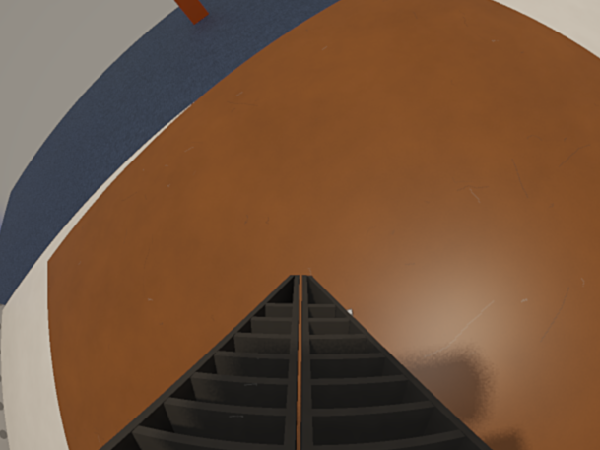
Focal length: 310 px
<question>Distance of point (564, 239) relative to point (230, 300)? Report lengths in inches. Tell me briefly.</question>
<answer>roughly 7.4 inches</answer>
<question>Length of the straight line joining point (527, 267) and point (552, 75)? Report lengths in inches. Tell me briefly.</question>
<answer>Somewhere around 5.5 inches.</answer>
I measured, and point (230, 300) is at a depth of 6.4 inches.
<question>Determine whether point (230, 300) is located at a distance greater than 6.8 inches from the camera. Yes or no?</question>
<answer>no</answer>
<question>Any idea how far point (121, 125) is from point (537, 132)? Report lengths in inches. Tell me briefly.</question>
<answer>96.2 inches</answer>
